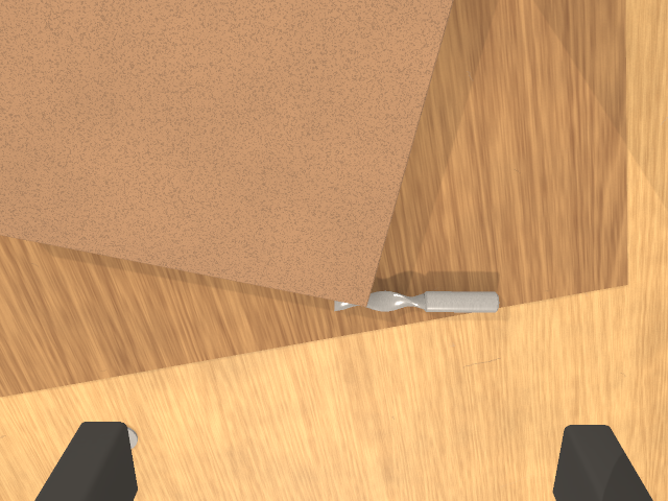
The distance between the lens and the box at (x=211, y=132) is 31.6cm.
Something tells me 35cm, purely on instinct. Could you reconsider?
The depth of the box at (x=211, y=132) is 31.6cm.
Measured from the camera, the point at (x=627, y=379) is 41.5cm away.
